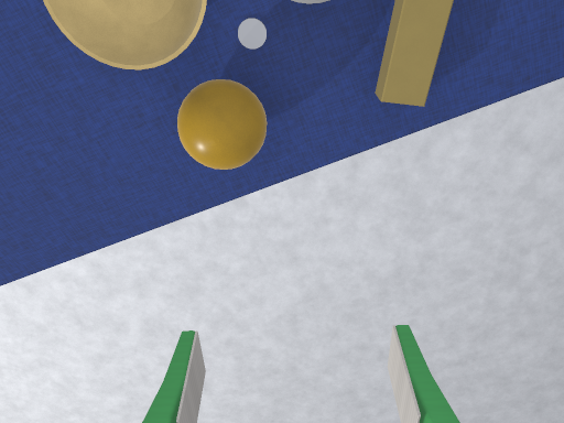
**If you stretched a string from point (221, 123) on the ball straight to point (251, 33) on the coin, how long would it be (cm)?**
8.2

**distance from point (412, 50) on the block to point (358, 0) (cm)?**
5.4

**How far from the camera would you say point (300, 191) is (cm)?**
126.5

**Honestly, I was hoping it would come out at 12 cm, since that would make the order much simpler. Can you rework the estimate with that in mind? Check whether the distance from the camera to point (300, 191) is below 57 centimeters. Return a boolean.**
False

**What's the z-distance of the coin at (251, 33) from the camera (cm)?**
33.4

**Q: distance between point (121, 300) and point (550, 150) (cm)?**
135.4

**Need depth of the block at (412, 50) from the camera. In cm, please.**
31.5

